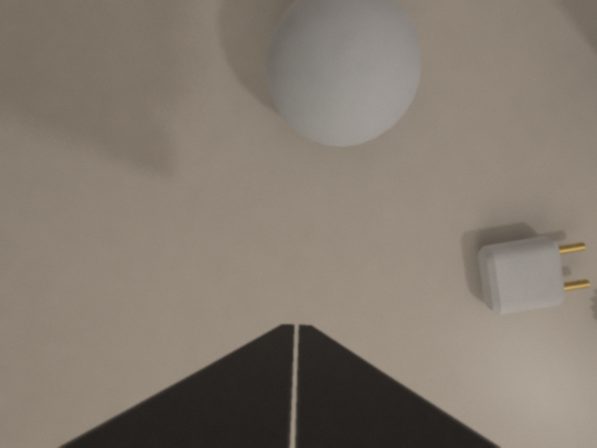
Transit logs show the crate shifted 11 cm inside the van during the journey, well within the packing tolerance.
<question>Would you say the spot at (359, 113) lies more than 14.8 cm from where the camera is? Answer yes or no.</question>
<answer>Yes.</answer>
